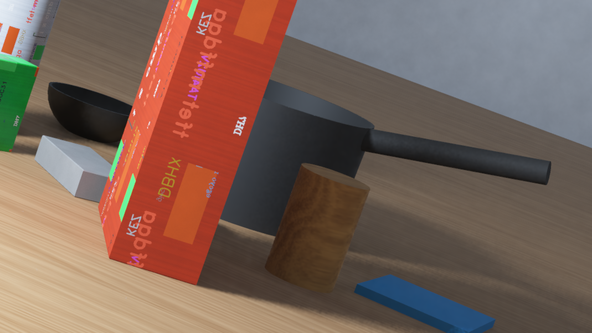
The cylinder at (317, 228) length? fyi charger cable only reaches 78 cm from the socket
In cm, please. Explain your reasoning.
Depth ≈ 129.9 cm
Edge pixels: (296, 284), (337, 171)
Apparent size = sqrt((337 - 296)^2 + (284 - 171)^2) = 120 px
Focal length ≈ 1630 px
Real size = depth * apparent size / focal length = 129.9 * 120 / 1630 = 9.6 cm
